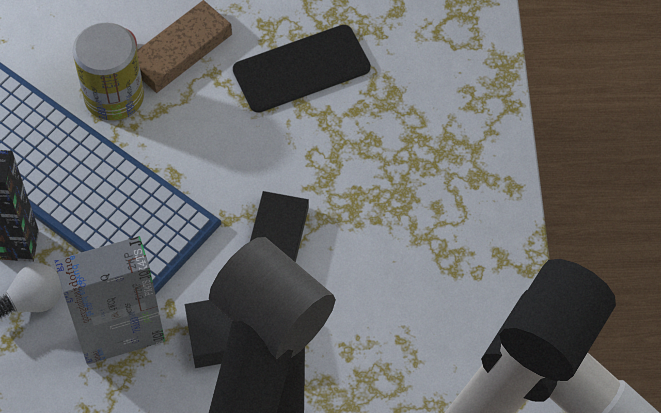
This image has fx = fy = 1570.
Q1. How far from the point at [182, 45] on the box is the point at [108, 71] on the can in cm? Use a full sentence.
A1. A straight line from the point at [108, 71] on the can to the point at [182, 45] on the box would be 14.6 centimeters long.

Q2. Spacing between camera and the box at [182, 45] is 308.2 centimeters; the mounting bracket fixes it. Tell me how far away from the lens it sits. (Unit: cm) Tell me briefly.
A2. The scene depth at the box at [182, 45] is 308.2 centimeters.

